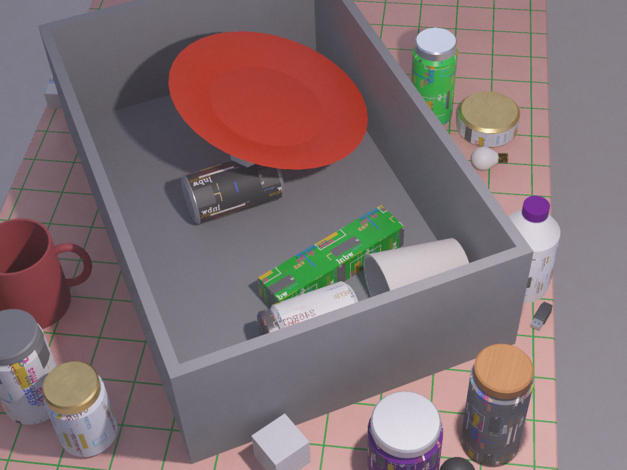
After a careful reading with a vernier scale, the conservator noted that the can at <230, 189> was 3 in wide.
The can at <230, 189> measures 3 in across.
